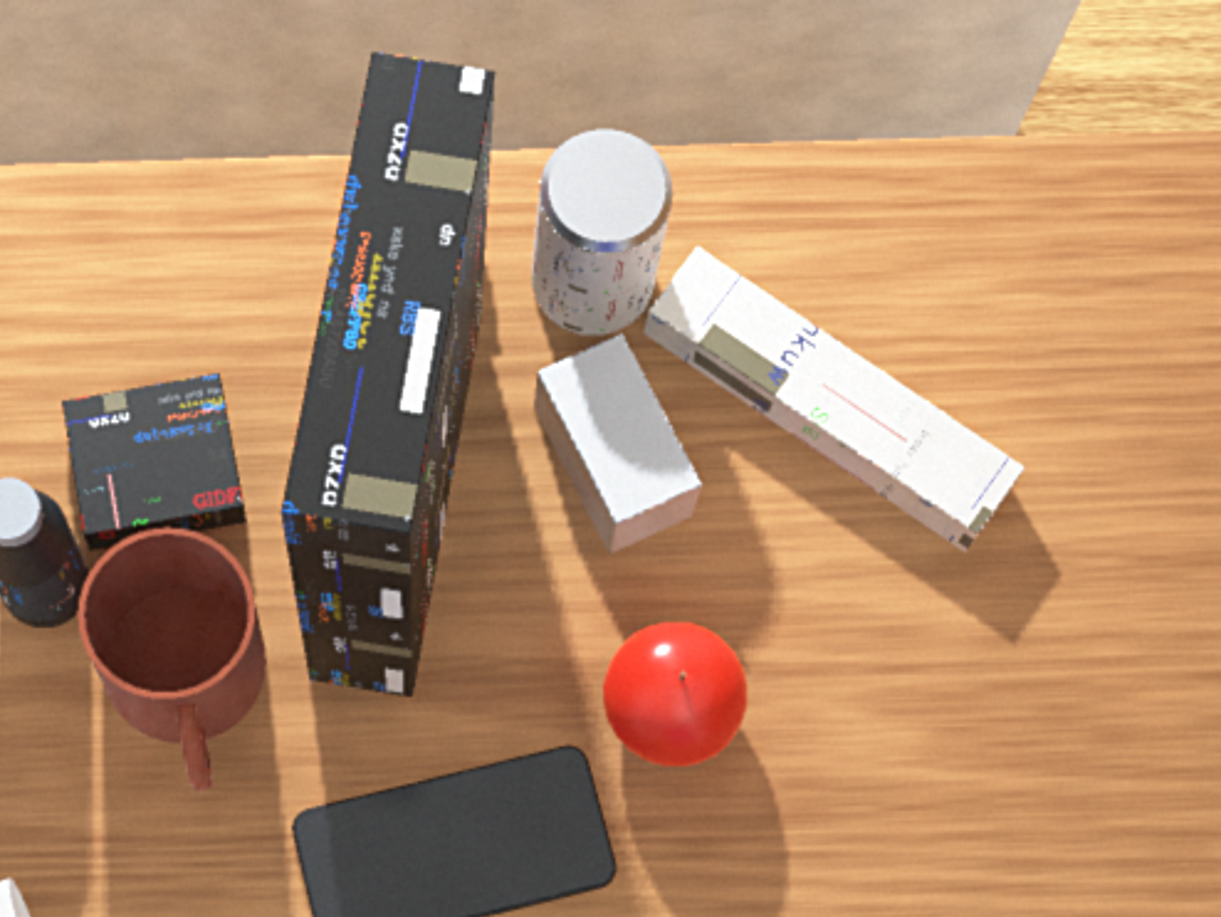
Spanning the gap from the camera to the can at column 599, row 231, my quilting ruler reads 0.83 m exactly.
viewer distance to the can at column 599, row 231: 0.83 m
